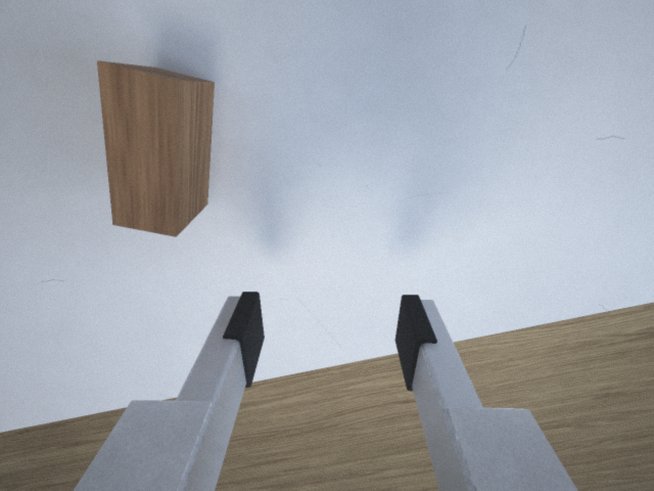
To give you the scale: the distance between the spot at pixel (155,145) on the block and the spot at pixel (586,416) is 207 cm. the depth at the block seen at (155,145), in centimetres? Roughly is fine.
11 cm

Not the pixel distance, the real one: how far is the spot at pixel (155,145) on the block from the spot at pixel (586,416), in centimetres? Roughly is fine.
207 cm

